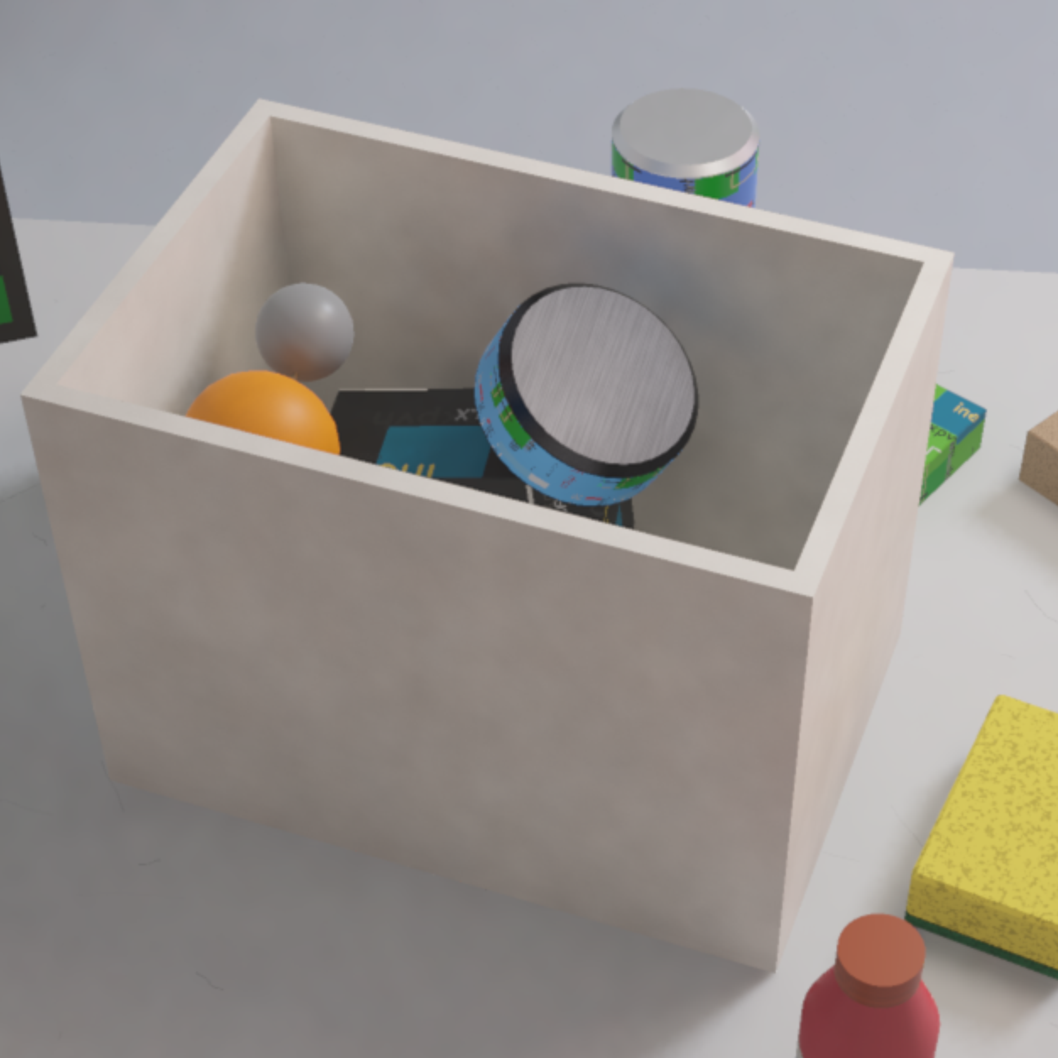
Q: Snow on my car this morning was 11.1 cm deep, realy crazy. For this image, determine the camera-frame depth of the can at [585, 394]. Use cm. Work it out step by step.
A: True size: about 8.3 cm
Edges: (503, 326), (668, 464)
Apparent size = sqrt((668 - 503)^2 + (464 - 326)^2) = 215 px
Focal length: about 2340 px
Depth = focal length * true size / apparent size = 2340 * 8.3 / 215 = 90.3 cm
